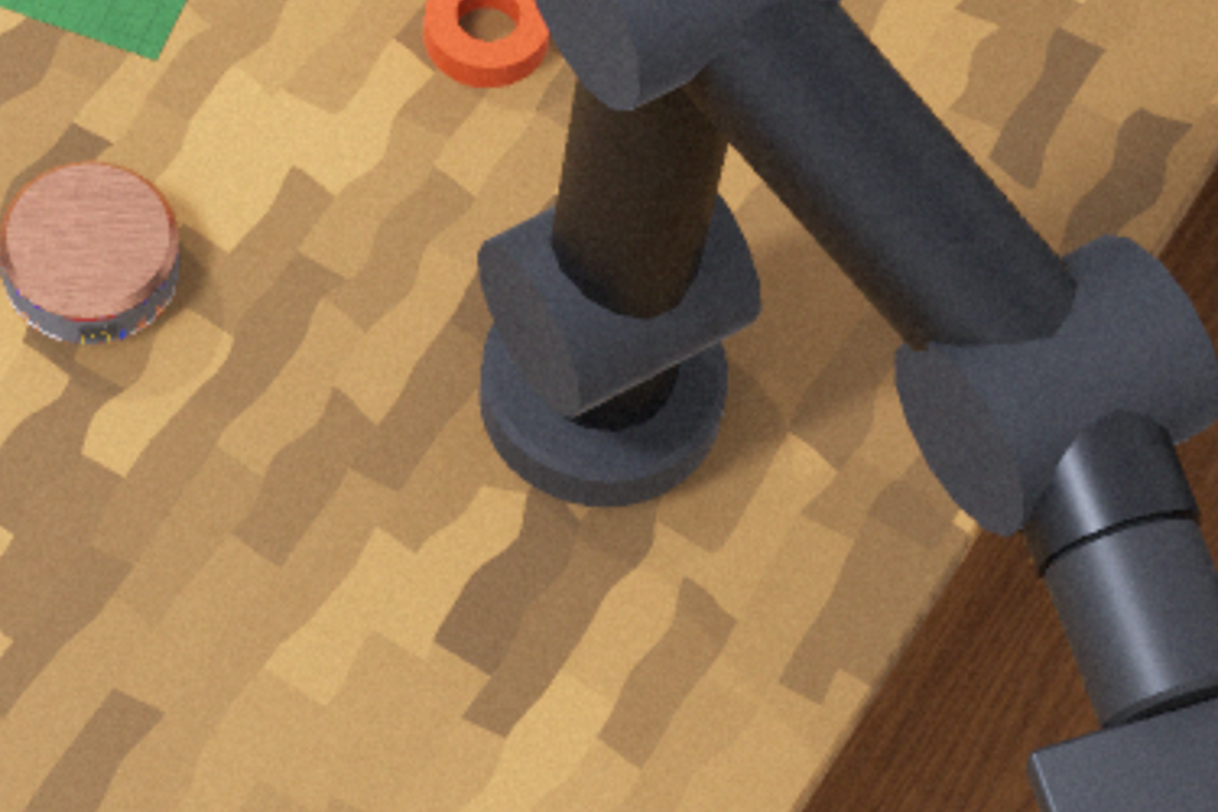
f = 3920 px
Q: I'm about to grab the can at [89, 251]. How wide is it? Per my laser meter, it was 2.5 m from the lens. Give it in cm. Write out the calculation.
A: Depth = 250.0 cm (your figure)
Edge pixels: (1, 253), (177, 253)
Size in the image = 177 − 1 = 176 px
Real size = depth × size in the image ÷ focal length = 250.0 × 176 ÷ 3920 = 11.2 cm
